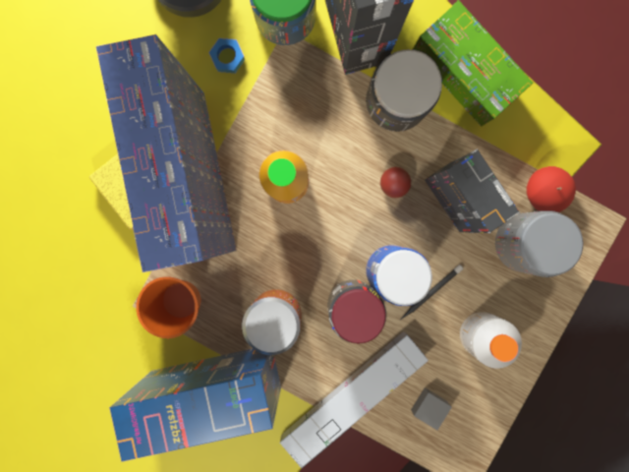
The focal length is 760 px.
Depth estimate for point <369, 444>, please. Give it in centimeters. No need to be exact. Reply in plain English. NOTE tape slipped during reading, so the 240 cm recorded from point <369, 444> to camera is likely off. Somewhere near 180 cm.
